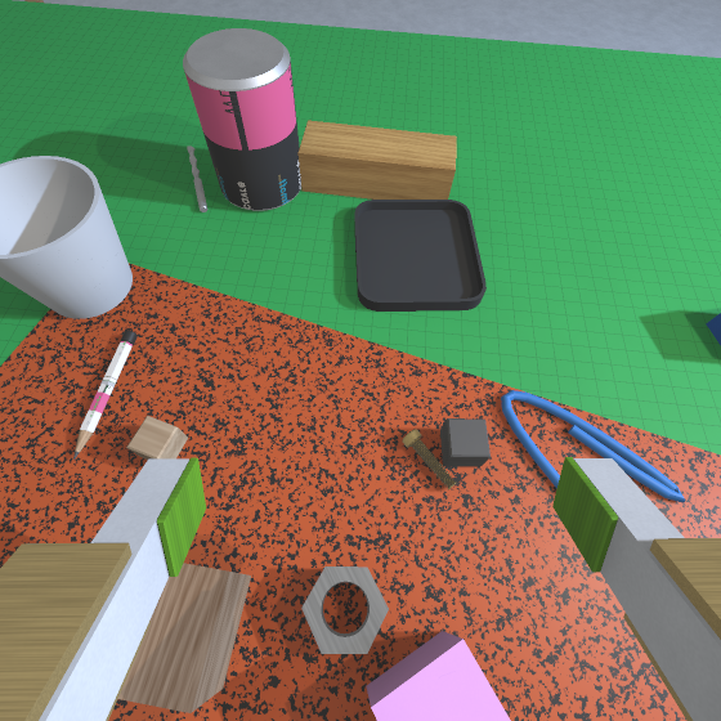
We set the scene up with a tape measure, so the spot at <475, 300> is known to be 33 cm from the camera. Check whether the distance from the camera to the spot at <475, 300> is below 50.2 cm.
yes
